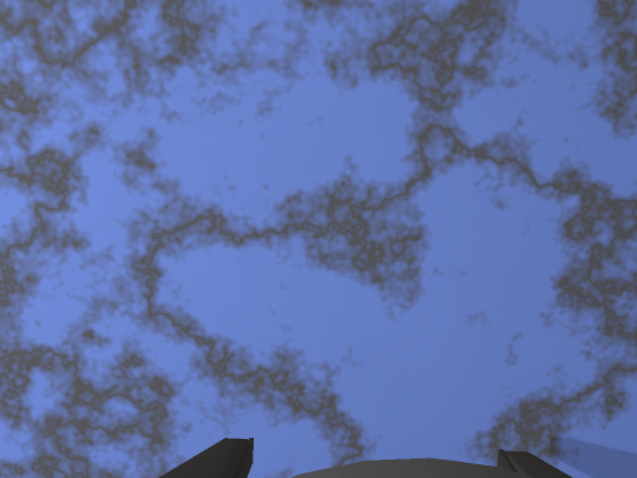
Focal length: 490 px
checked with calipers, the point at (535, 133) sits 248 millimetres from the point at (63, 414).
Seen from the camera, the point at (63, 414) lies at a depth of 229 millimetres.
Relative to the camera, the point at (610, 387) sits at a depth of 225 millimetres.
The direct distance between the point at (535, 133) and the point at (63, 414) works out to 248 millimetres.
